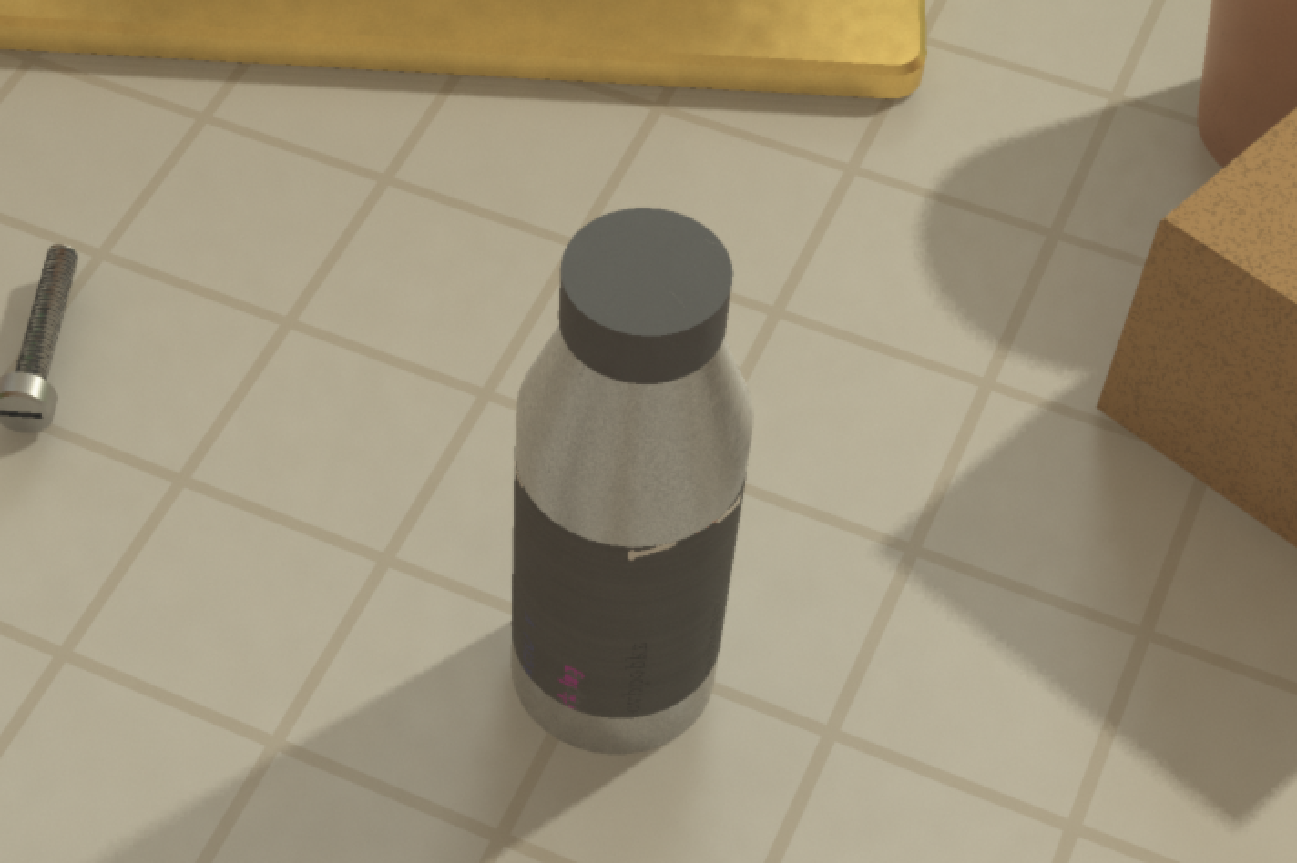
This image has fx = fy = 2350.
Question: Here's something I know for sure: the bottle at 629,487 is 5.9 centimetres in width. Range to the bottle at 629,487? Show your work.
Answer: Actual size ≈ 5.9 cm, as given
Endpoints: (513, 476), (743, 484)
Size in the image = √((743 − 513)² + (484 − 476)²) = 230 px
Distance from the camera = focal length × actual size ÷ size in the image = 2350 × 5.9 ÷ 230 = 60.3 cm
